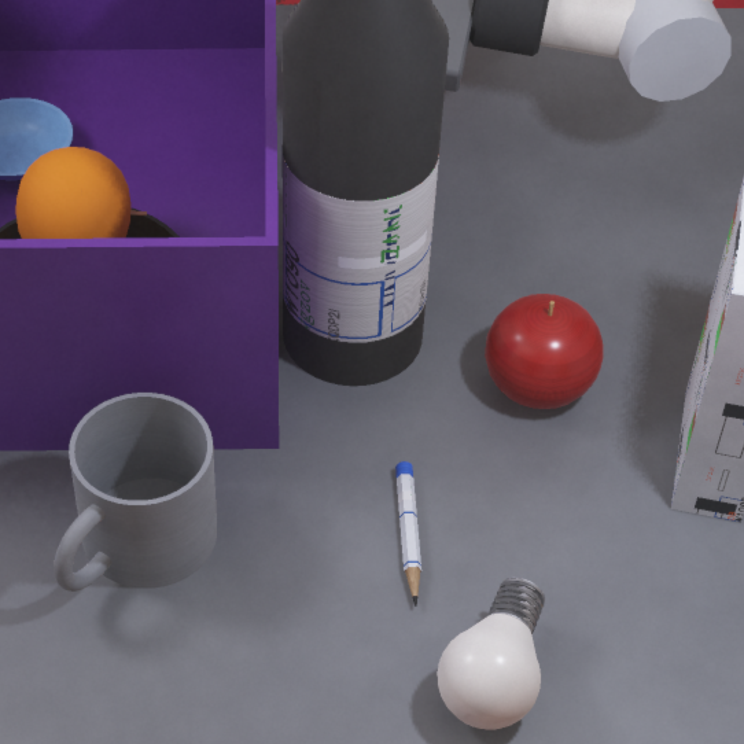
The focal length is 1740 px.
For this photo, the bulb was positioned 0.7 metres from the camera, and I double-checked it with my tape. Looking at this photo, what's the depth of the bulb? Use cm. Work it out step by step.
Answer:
Distance = 70.0 cm (your figure)
Answer: 70.0 cm
